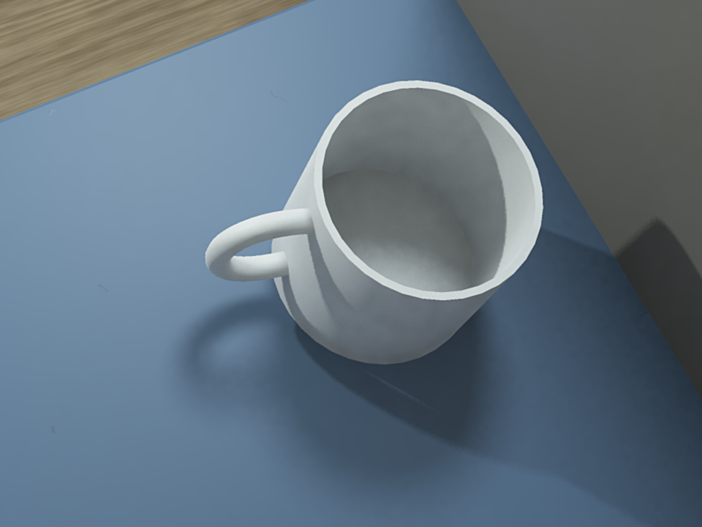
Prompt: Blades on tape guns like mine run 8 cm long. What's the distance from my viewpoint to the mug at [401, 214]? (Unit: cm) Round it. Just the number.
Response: 65

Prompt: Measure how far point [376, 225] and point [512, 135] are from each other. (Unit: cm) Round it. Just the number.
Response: 8

